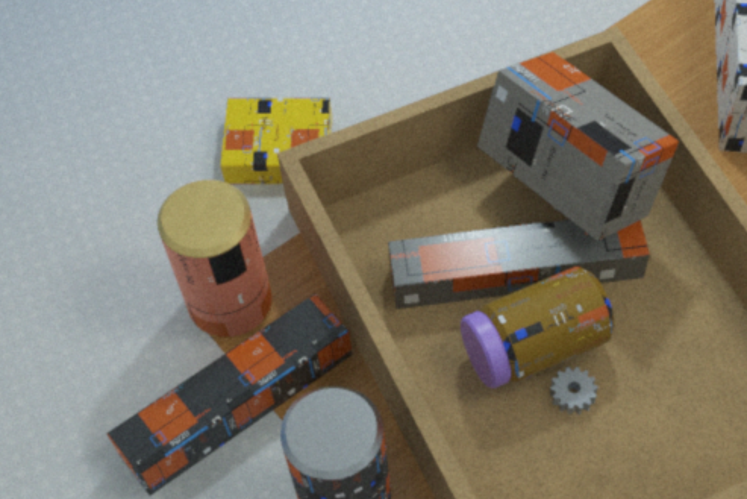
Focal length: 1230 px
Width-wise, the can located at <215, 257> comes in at 6.4 cm.
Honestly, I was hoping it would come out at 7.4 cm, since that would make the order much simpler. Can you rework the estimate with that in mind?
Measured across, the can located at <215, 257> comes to 6.4 cm.
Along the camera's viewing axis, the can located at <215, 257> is 85.1 cm out.
